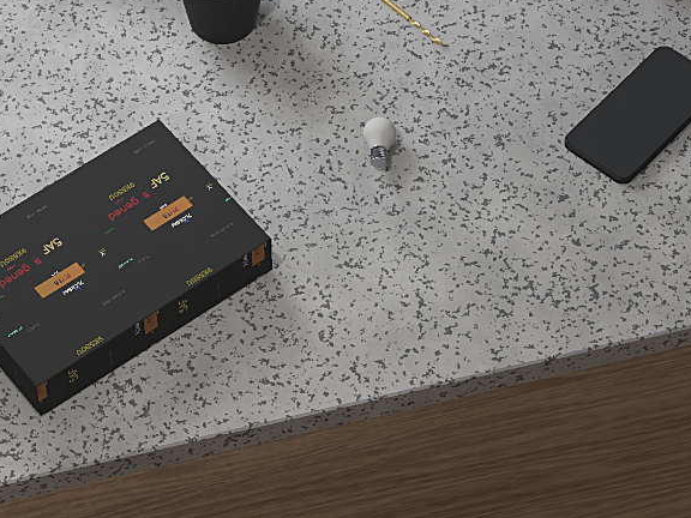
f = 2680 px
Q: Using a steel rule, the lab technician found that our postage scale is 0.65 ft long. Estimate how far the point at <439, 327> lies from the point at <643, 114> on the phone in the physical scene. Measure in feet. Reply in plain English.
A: As the crow flies, the point at <643, 114> on the phone to the point at <439, 327> is 0.9 ft.
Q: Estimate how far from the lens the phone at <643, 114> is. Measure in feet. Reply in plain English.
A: The camera sees the phone at <643, 114> at a depth of 7.5 ft.
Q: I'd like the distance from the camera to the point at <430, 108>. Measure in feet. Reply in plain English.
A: The distance from the camera to the point at <430, 108> is 7.5 ft.
